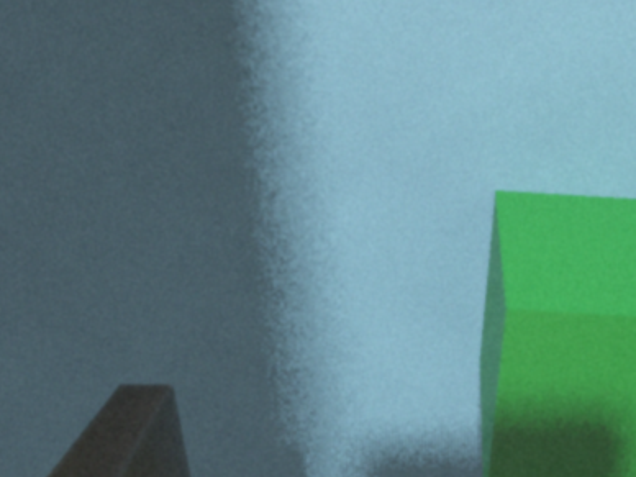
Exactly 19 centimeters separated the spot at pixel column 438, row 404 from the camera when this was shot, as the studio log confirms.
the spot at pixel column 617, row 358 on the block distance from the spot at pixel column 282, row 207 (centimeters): 8.4
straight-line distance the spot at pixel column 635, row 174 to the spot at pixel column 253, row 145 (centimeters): 8.5
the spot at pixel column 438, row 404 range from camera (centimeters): 19
